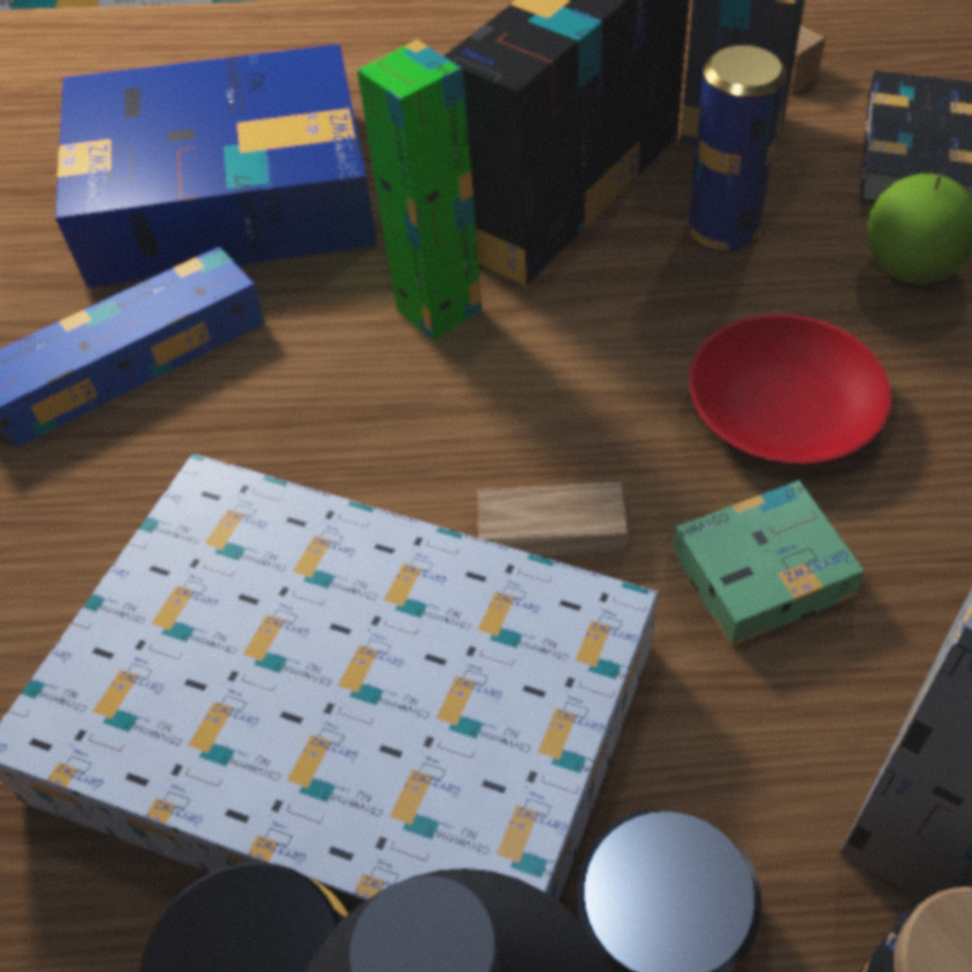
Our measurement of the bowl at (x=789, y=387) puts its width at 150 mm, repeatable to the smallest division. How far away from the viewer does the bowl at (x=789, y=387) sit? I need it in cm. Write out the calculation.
Actual size = 15.0 cm (given)
Edges: (690, 388), (889, 388)
Size in the image = 889 − 690 = 199 px
Focal length ≈ 1140 px
Depth = focal length × actual size ÷ size in the image = 1140 × 15.0 ÷ 199 = 85.9 cm
